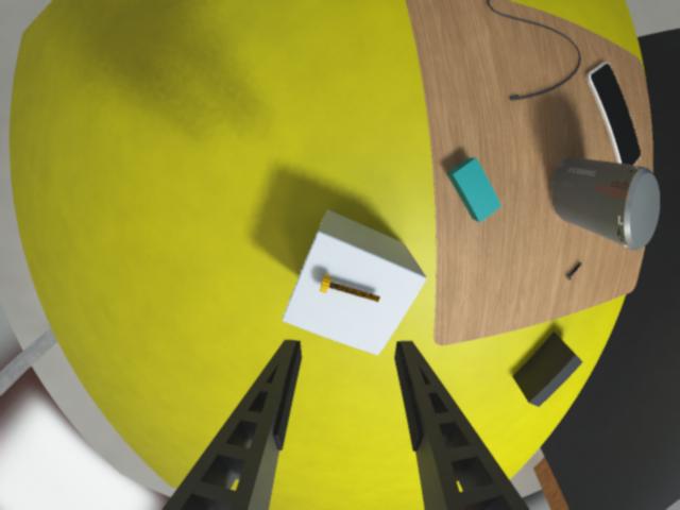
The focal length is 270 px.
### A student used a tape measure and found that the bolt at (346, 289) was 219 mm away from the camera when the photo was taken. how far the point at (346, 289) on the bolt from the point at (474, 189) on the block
186 mm

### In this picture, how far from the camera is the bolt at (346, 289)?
219 mm

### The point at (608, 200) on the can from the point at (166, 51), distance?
568 mm

